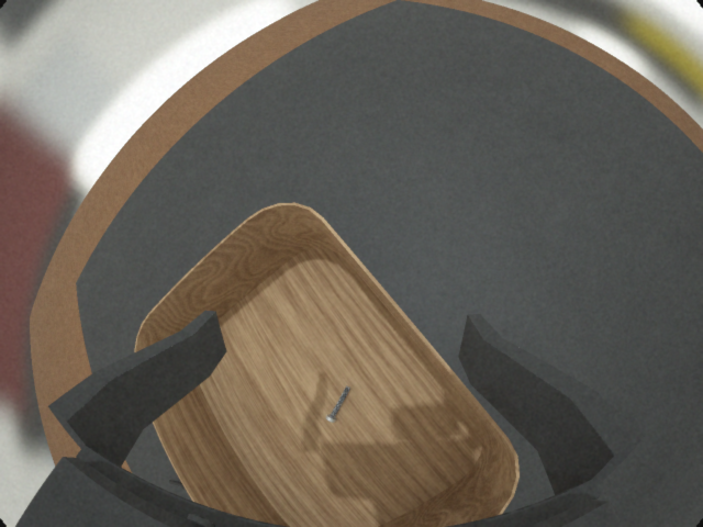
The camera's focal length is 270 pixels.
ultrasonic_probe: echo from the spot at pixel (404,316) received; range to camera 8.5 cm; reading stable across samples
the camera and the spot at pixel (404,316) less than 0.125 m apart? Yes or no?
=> Yes
